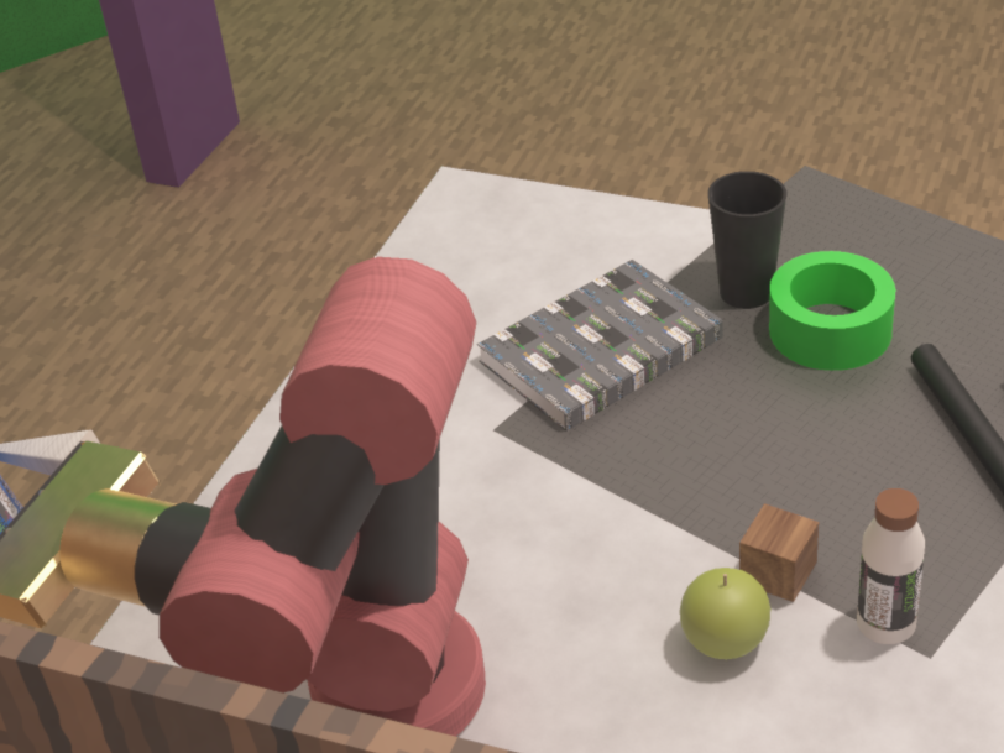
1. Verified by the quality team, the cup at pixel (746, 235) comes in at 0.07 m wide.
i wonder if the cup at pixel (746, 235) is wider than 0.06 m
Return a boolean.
true
